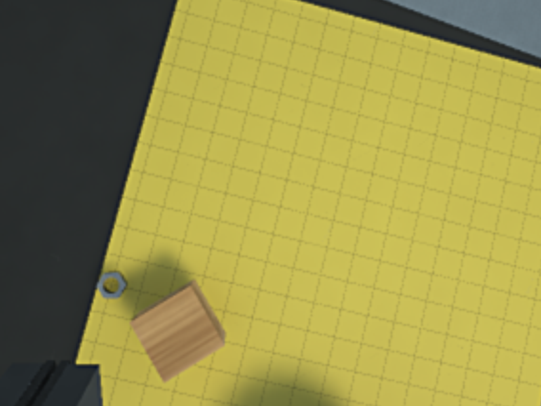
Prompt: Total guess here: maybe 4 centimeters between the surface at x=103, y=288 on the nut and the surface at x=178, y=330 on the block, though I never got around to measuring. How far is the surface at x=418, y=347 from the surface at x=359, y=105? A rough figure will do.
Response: 17 centimeters or so.

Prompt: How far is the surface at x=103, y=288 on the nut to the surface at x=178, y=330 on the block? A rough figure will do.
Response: I'd say 6 centimeters.

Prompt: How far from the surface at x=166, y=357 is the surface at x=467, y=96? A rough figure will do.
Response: Looks like 27 centimeters.

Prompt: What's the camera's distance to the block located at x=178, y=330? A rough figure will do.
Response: It's 36 centimeters away.

